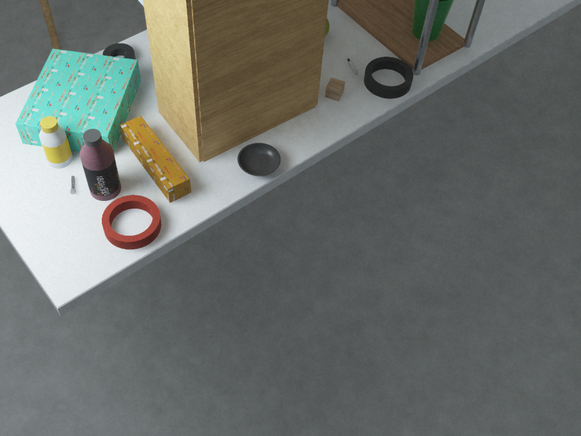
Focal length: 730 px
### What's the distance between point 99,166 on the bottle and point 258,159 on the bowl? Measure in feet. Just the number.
1

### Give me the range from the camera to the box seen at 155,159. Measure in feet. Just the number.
4

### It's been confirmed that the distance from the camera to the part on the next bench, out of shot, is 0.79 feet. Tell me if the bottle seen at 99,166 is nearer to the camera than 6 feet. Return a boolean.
true

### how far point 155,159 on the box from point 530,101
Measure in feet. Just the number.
6

